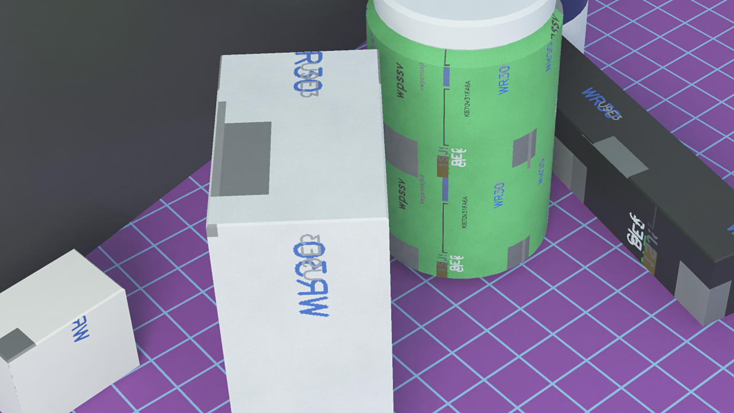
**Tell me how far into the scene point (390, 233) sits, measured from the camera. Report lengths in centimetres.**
68.6

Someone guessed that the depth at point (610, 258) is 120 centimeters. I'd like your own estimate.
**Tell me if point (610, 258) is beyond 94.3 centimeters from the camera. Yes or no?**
No.

